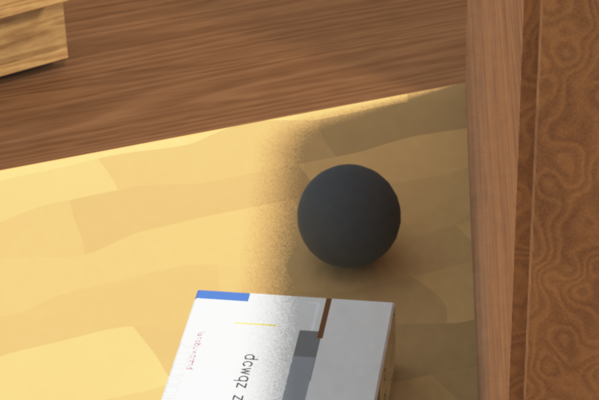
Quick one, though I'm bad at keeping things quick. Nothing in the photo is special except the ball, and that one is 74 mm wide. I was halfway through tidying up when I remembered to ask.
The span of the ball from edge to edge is 74 mm.
